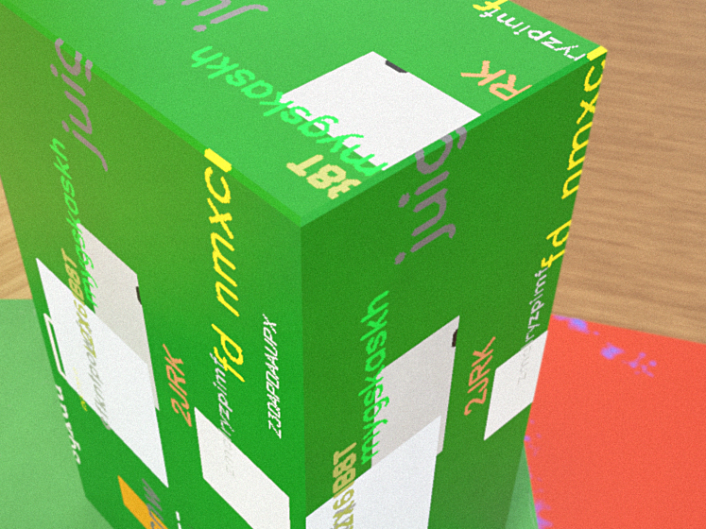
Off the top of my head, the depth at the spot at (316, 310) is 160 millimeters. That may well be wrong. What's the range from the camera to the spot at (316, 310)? 149 millimeters
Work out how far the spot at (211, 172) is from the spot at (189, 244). 20 millimeters
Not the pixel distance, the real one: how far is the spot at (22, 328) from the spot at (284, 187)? 233 millimeters
